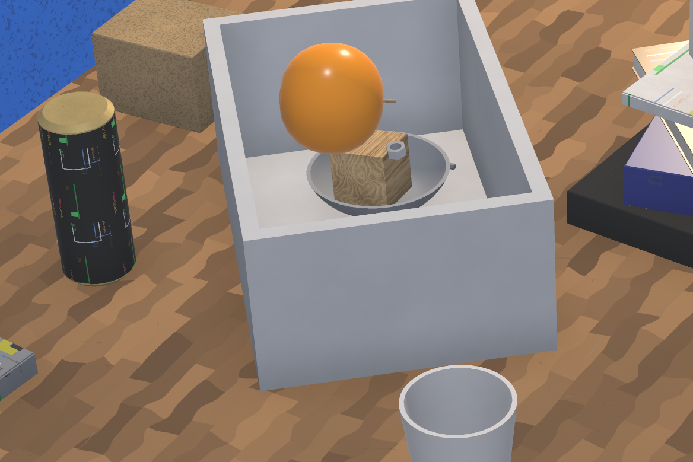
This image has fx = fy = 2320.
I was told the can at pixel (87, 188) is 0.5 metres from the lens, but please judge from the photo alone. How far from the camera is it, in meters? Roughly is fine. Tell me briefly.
Approximately 1.6 metres.
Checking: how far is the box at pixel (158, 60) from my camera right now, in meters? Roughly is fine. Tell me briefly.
Somewhere near 1.8 metres.
